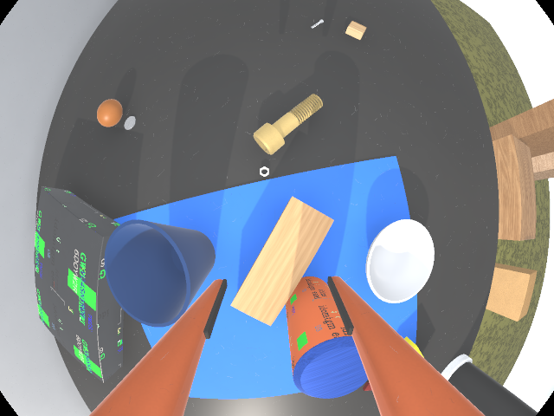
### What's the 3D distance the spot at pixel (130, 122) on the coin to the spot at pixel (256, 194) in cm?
approx. 22.1 centimeters

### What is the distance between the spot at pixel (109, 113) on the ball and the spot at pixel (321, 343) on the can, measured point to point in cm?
approx. 34.5 centimeters

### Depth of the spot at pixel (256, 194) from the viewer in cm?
approx. 22.7 centimeters

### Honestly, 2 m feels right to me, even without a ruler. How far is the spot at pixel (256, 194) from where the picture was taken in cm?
approx. 22.7 centimeters

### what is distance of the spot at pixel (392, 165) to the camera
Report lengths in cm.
approx. 22.9 centimeters

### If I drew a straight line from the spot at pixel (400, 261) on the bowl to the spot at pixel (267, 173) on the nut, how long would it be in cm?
approx. 19.5 centimeters

